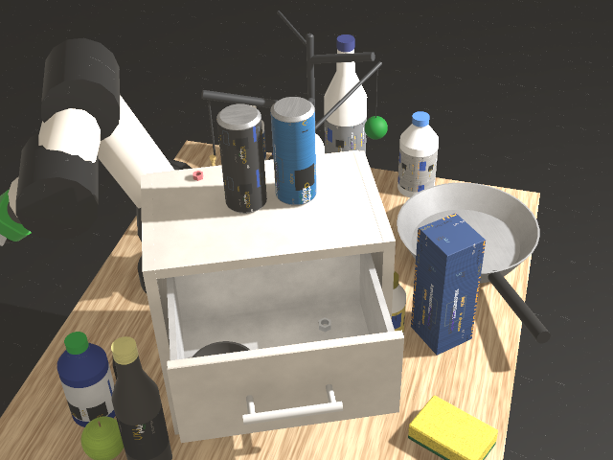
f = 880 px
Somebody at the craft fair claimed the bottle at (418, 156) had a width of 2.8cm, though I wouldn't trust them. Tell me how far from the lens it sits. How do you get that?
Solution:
Real size ≈ 6.7 cm
Endpoints: (400, 153), (437, 155)
Apparent size = √((437 − 400)² + (155 − 153)²) = 37 px
Distance = focal length × real size / apparent size = 880 × 6.7 / 37 = 159.4 cm
